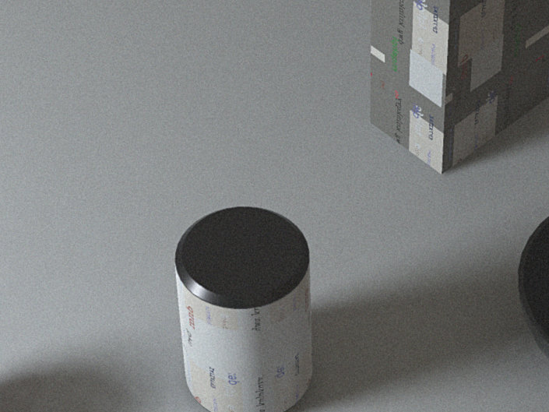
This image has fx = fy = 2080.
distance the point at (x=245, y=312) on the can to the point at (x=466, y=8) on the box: 0.24 metres
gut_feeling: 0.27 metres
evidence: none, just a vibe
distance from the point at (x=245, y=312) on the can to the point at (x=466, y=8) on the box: 0.24 metres
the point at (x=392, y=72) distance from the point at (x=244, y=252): 0.22 metres
